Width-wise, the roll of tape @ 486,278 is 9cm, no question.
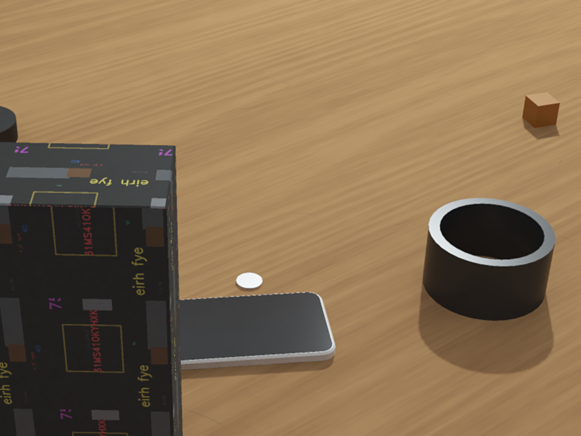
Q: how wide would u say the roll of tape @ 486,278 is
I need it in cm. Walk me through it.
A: True span ≈ 9.0 cm, as given
No estimate is needed, so the answer is 9.0 cm.
